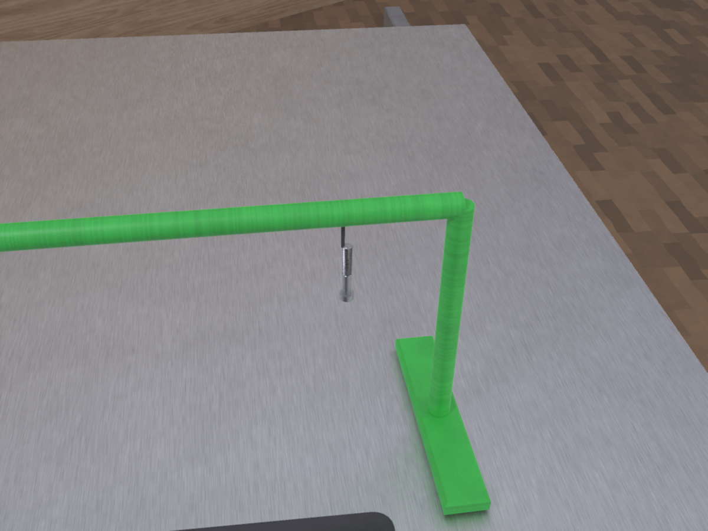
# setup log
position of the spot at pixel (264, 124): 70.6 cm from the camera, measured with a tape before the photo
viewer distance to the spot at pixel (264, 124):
70.6 cm
